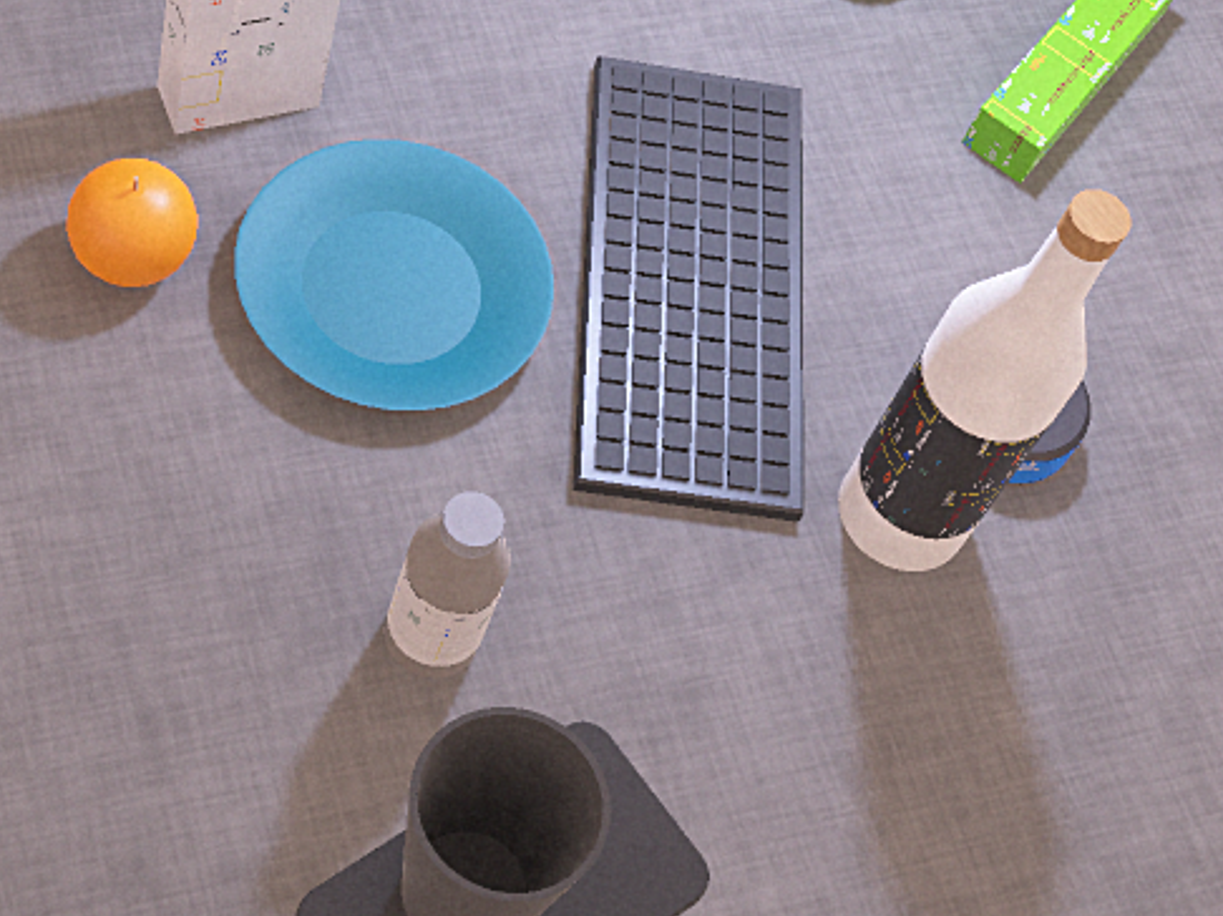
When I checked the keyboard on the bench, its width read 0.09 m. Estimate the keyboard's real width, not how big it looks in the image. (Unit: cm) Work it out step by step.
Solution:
Actual span ~ 9.0 cm (as stated)
There's nothing to calculate: the width is 9.0 cm.
